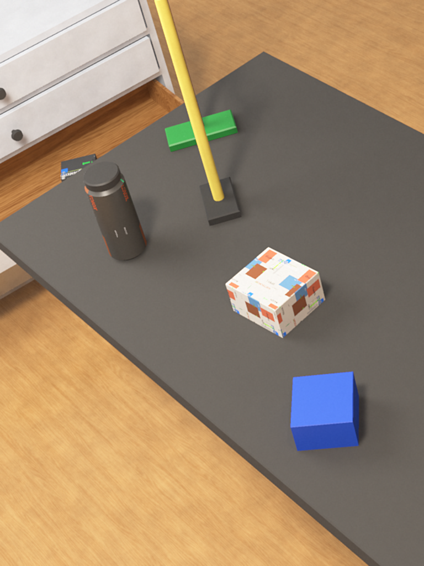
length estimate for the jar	0.5 ft.
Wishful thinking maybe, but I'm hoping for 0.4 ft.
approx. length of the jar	0.5 ft.
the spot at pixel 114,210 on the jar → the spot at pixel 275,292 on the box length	1 ft.
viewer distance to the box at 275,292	6.1 ft.
